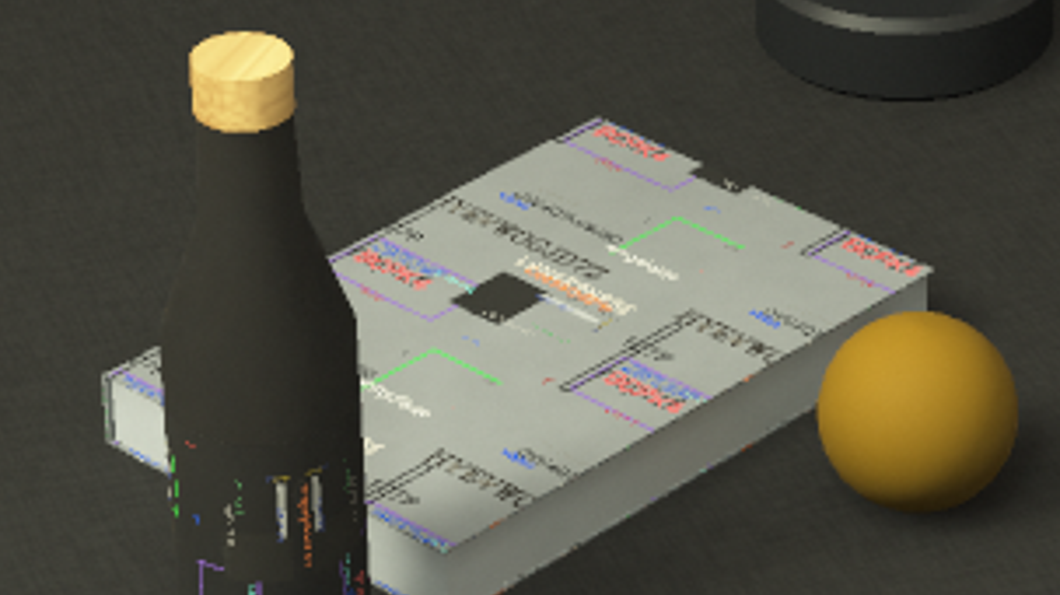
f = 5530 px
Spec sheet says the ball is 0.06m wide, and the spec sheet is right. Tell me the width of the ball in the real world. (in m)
0.06
